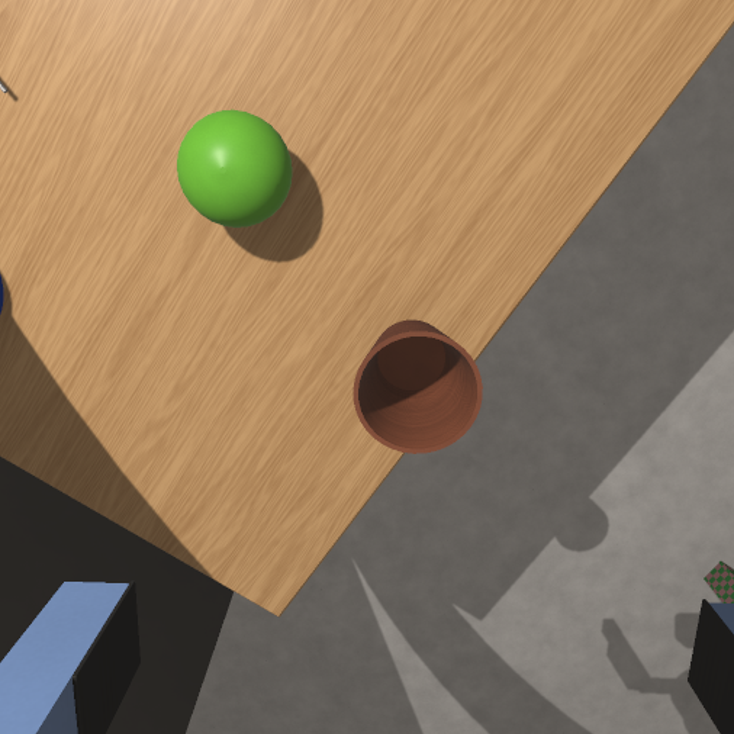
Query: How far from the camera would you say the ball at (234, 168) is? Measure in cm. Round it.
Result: 36 cm
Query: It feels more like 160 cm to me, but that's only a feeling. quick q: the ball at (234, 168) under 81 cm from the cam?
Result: Yes
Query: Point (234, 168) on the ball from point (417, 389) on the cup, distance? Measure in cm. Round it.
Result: 19 cm
